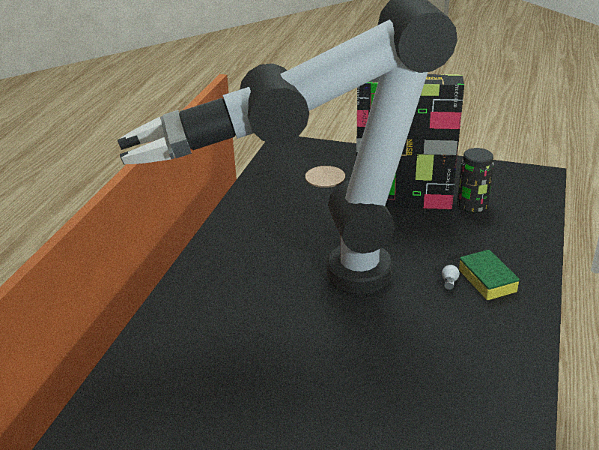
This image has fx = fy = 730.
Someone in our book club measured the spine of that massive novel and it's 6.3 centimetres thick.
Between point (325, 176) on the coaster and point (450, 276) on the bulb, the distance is 44.7 centimetres.
